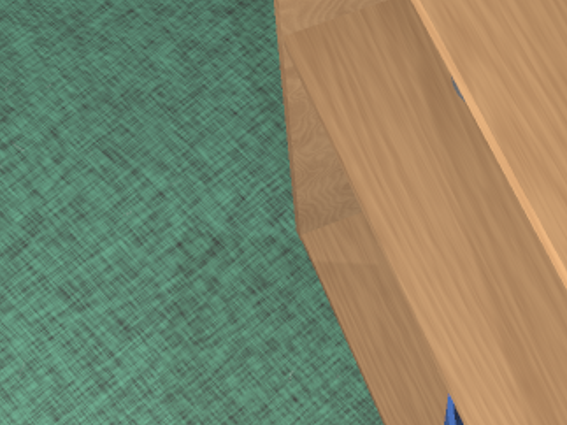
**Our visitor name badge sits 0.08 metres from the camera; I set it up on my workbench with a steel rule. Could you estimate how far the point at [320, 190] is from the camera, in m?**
Along the camera's viewing axis, the point at [320, 190] is 0.772m out.

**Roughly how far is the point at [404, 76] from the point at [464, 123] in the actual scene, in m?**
The straight-line distance between the point at [404, 76] and the point at [464, 123] is 0.035m.

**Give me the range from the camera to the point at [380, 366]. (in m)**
The distance between the lens and the point at [380, 366] is 0.771m.

